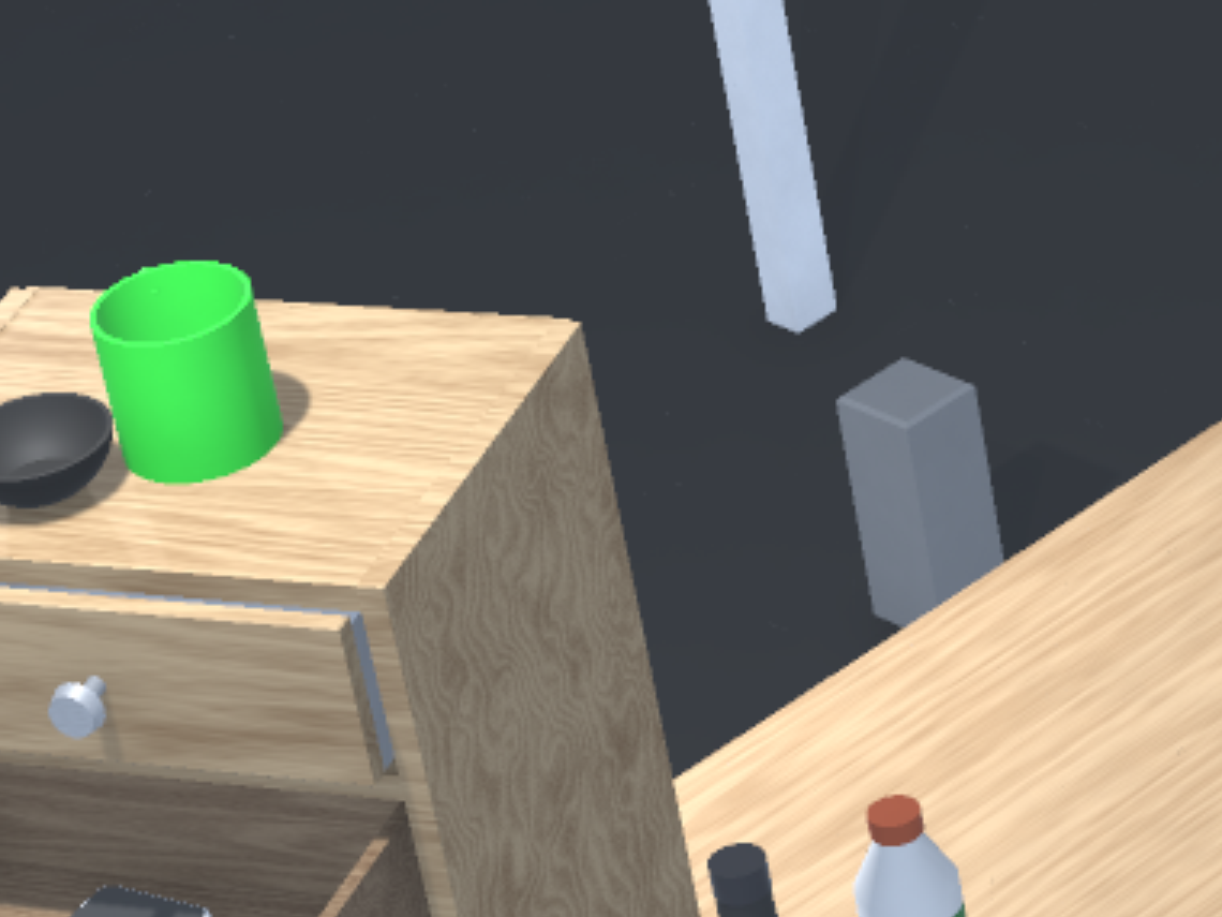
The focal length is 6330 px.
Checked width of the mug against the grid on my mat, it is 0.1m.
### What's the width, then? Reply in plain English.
In reality, the mug is 0.1m wide.

